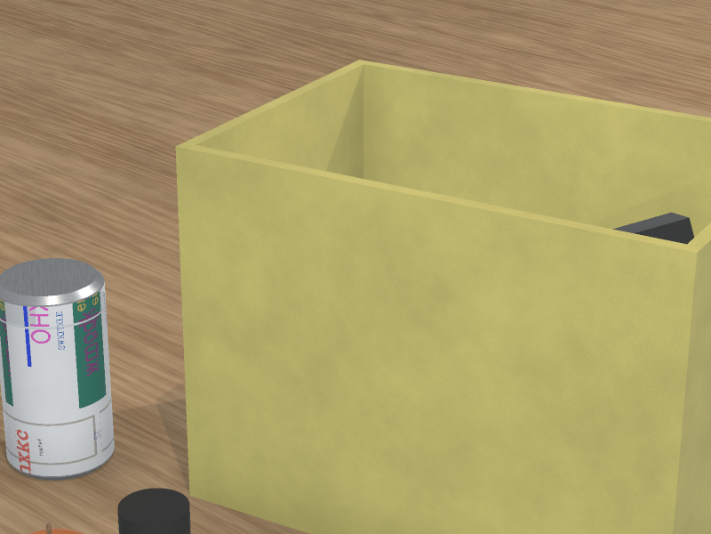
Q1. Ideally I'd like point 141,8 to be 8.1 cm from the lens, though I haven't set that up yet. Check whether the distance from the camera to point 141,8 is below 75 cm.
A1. no

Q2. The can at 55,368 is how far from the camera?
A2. 101.5 cm

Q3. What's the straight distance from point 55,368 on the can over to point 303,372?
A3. 16 cm

